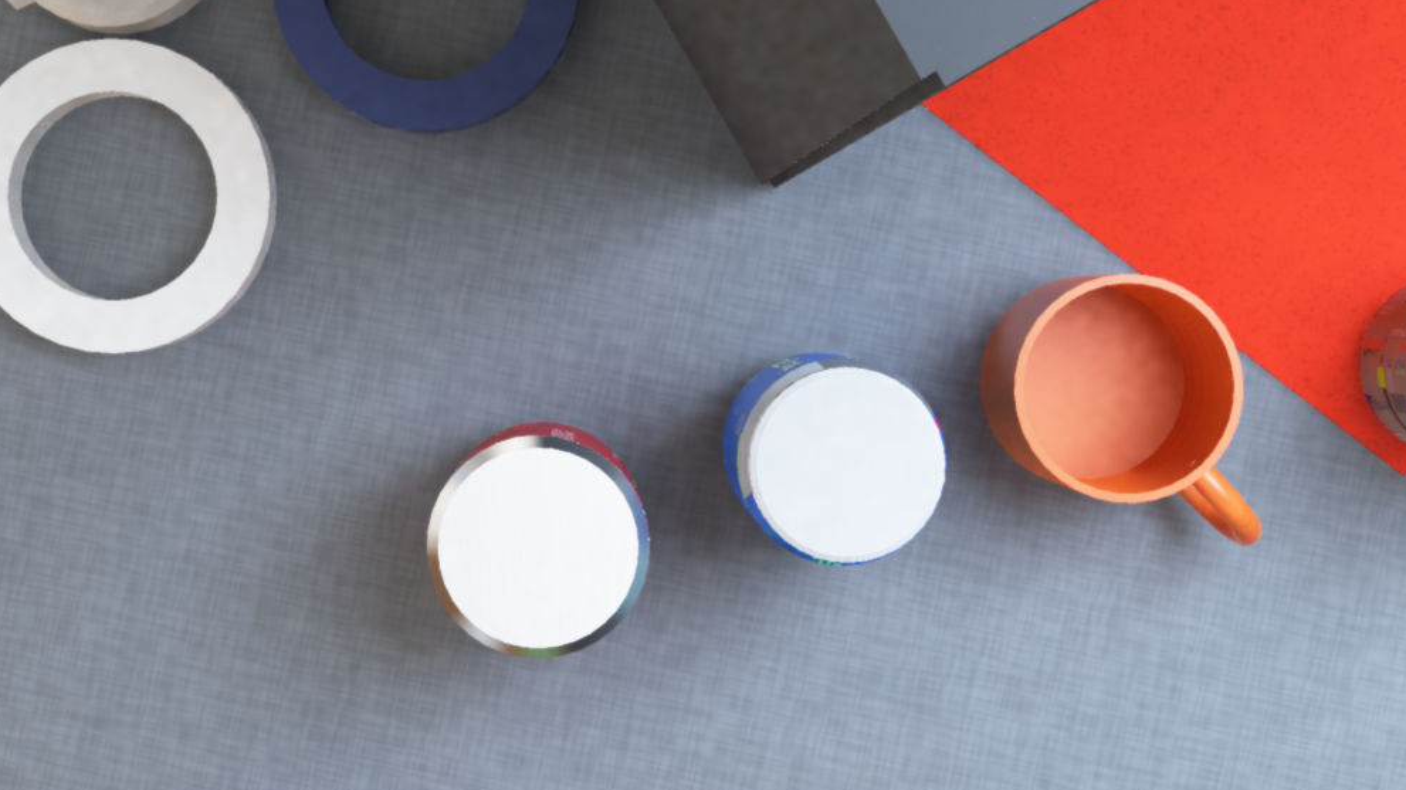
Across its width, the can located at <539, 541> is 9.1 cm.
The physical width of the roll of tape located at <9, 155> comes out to 14.3 cm.
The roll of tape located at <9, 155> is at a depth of 123.5 cm.
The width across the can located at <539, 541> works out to 9.1 cm.
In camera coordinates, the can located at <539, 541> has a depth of 112.8 cm.
